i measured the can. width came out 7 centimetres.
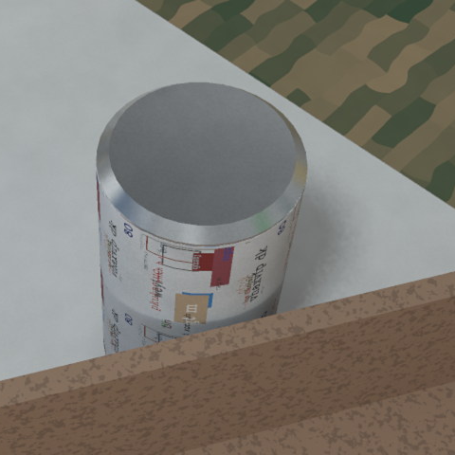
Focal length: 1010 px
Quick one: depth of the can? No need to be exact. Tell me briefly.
The camera is 33 centimetres from the can.
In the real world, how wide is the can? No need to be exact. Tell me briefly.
From what you told me, 7 centimetres.
